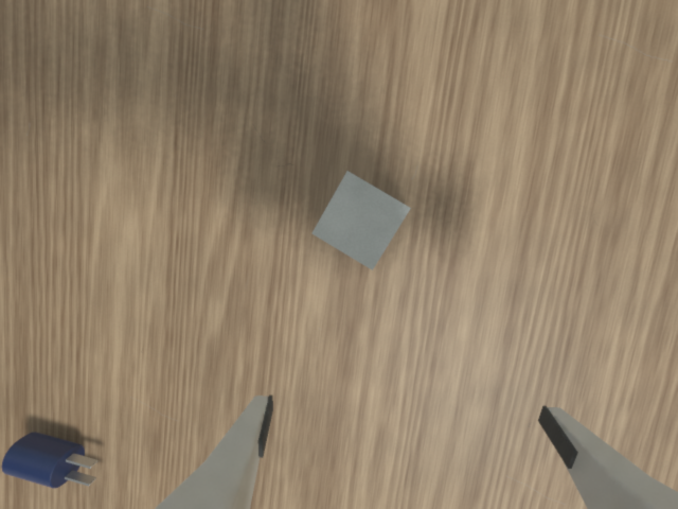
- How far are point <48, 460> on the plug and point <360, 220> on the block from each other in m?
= 0.25
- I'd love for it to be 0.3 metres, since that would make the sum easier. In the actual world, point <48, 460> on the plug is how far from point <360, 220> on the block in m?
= 0.25
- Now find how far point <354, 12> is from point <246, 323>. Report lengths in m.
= 0.185
